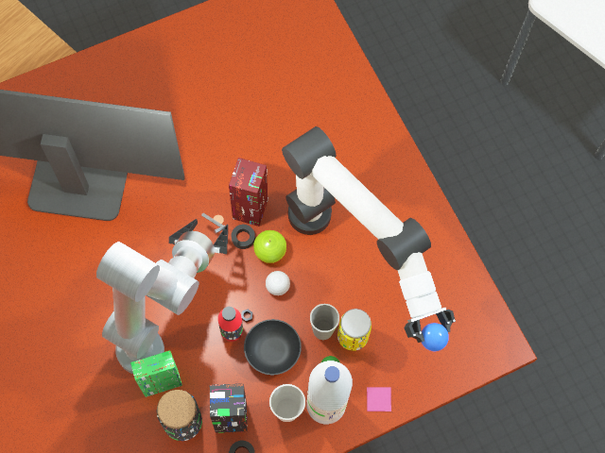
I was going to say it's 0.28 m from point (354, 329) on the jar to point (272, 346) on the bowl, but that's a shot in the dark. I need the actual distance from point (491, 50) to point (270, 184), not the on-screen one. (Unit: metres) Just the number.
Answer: 1.22
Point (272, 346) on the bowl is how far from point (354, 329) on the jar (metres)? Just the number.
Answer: 0.21
